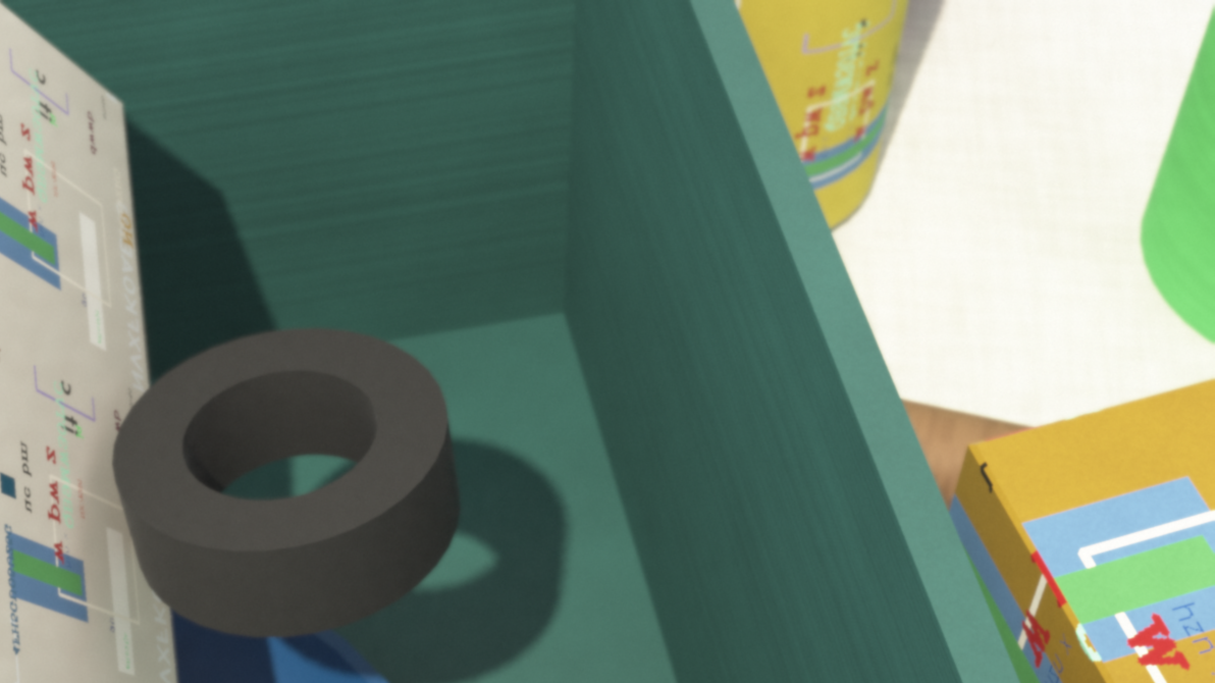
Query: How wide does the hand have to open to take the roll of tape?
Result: I'd say 5.3 cm.
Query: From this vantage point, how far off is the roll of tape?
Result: It's 33.4 cm away.
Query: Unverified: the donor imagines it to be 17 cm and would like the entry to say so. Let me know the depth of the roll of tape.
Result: 33.4 cm or so.
